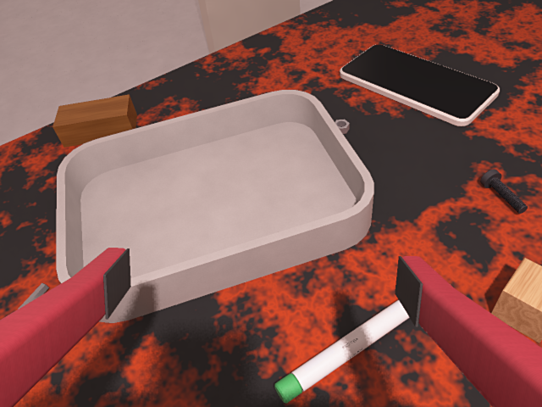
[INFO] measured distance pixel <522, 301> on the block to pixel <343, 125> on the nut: 0.223 m
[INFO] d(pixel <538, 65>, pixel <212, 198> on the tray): 0.354 m
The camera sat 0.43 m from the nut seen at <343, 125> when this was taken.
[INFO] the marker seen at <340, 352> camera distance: 0.273 m
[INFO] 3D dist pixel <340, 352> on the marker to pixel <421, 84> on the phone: 0.288 m
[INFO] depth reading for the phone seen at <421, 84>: 0.45 m
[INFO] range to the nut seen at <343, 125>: 0.43 m
